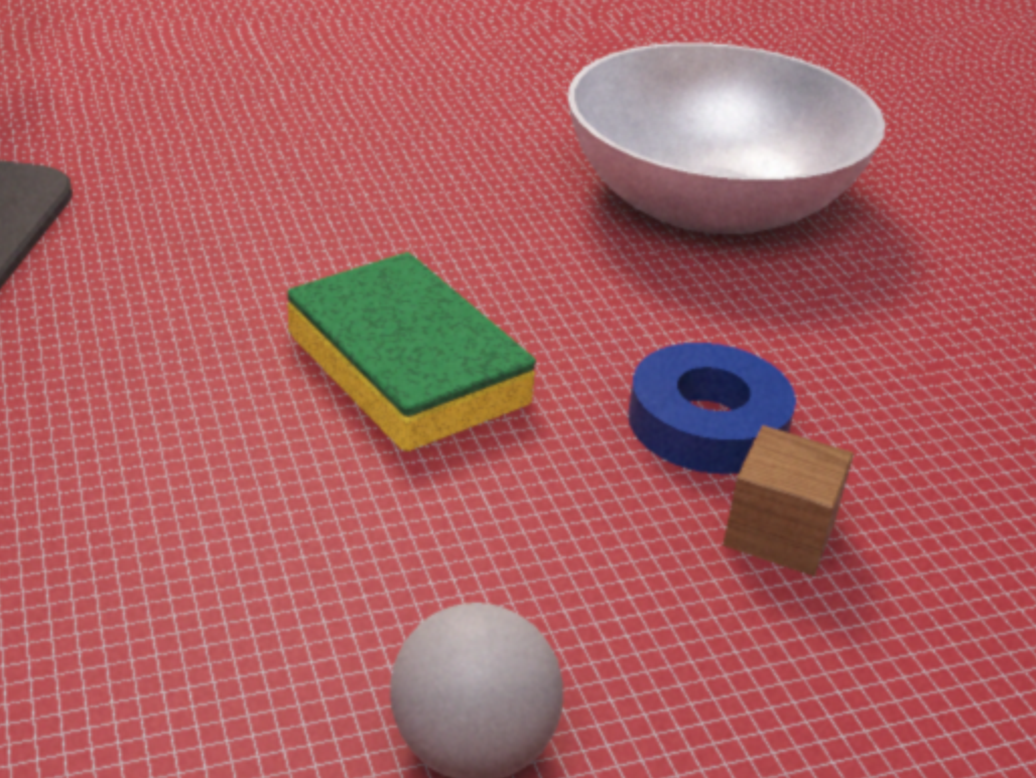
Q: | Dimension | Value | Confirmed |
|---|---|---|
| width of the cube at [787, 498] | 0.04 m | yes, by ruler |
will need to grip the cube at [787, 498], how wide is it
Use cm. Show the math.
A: Physical span = 4.0 cm, as given
So the width is 4.0 cm.
